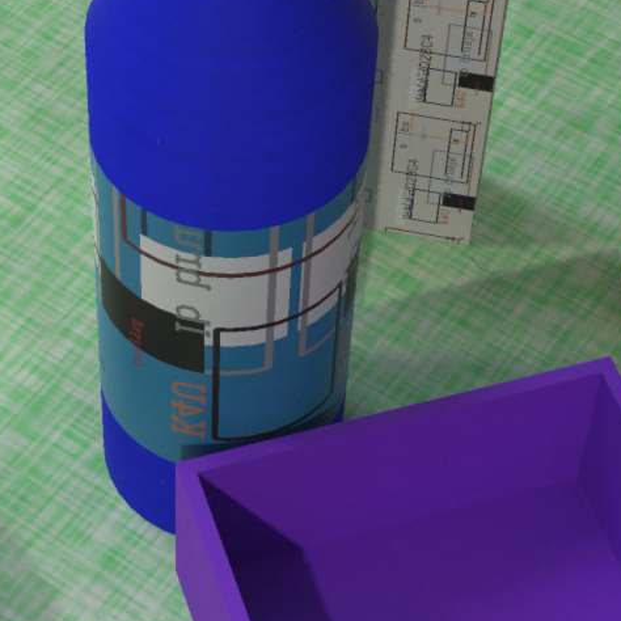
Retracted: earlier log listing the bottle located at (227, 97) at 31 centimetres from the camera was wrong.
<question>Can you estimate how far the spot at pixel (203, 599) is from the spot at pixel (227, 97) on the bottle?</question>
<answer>17 centimetres.</answer>
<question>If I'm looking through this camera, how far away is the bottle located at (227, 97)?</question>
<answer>54 centimetres.</answer>
